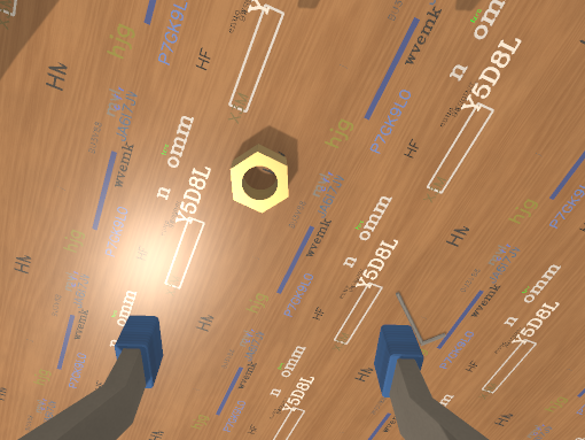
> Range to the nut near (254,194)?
Roughly 30.1 centimetres.
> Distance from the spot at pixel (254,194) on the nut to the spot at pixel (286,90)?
Roughly 7.4 centimetres.
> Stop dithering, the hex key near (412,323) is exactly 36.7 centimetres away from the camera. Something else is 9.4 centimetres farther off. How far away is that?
46.1 centimetres.
